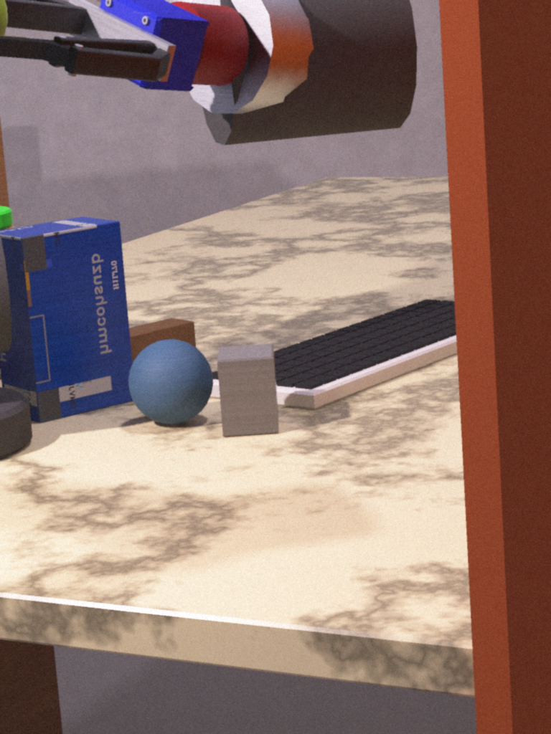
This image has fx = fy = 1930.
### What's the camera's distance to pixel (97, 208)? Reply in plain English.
198.7 in from the camera.

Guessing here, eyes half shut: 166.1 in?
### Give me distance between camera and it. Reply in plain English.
Pixel (97, 208) sits about 198.7 in away.

